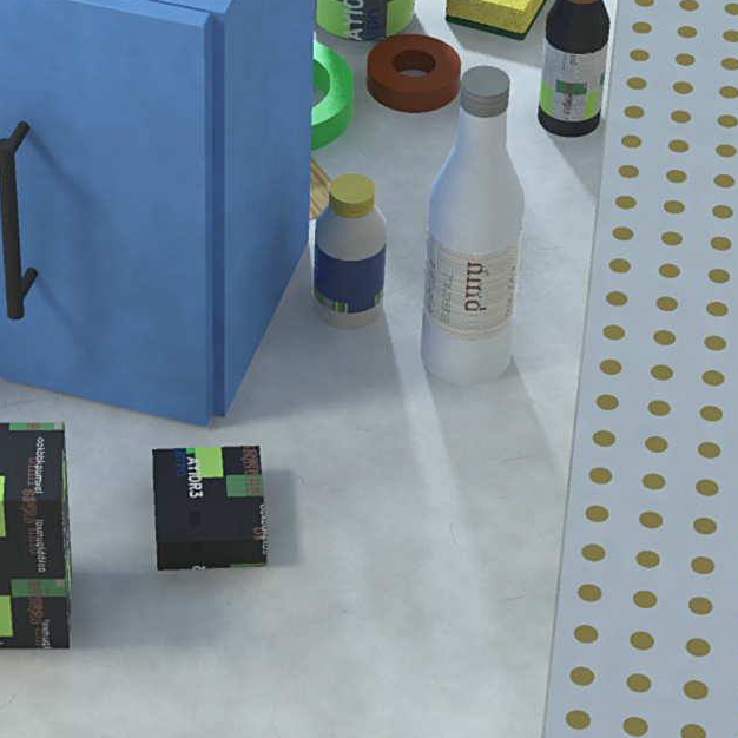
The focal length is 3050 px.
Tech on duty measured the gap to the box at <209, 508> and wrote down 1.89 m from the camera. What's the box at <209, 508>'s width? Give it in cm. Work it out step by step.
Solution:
Distance ≈ 189.0 cm (from the question)
Opposite edges: (155, 509), (263, 505)
Size in the image = √((263 − 155)² + (509 − 505)²) = 108 px
Physical size = distance × size in the image ÷ focal length = 189.0 × 108 ÷ 3050 = 6.7 cm
